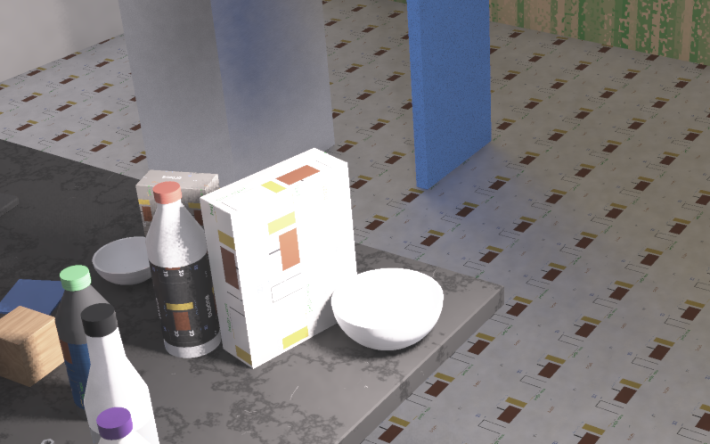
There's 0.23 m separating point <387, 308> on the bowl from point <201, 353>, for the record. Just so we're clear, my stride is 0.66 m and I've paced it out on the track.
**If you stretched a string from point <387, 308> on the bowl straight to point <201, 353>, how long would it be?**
I get 0.23 m.

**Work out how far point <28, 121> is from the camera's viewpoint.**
The depth is 3.84 m.

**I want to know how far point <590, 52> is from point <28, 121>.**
I get 1.86 m.

